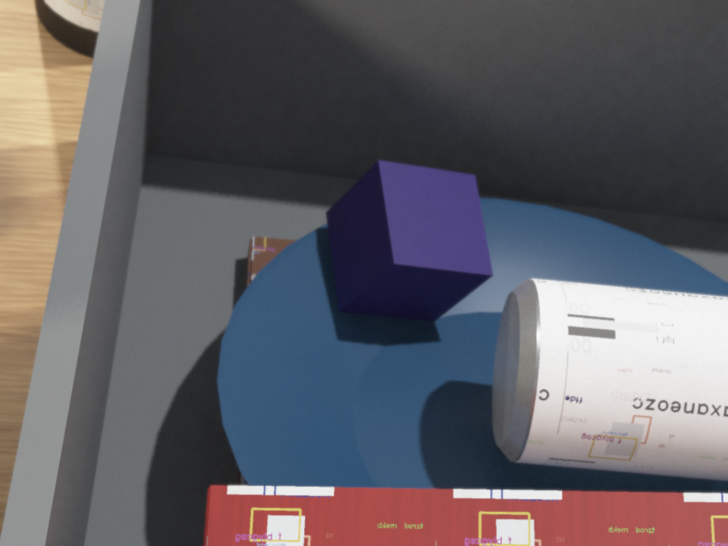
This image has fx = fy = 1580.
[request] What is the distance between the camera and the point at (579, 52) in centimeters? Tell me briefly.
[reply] Maybe 52.1 cm.
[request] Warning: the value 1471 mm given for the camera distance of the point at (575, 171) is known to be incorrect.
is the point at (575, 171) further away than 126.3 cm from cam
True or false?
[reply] false
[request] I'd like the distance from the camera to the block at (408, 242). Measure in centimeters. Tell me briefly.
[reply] 47.9 cm, roughly.
